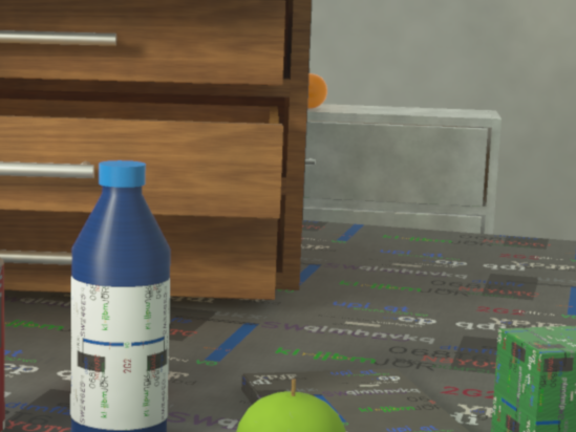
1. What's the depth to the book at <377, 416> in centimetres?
90.9 cm
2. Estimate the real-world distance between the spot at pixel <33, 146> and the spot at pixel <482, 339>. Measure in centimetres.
42.5 cm
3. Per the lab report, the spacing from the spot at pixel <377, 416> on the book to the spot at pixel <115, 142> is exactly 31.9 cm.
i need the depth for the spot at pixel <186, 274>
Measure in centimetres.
120.3 cm
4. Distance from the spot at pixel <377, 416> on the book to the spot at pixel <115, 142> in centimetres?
31.9 cm
